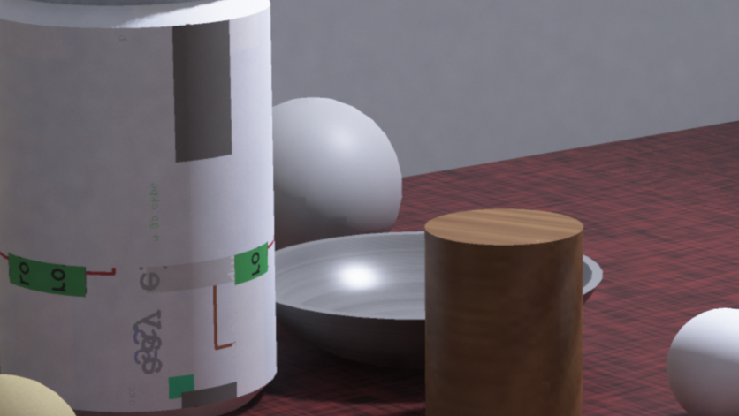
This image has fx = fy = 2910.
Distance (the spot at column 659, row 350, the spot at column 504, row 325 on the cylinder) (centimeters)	10.5
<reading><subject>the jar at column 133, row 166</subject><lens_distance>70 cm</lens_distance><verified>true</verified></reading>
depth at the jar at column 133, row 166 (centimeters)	70
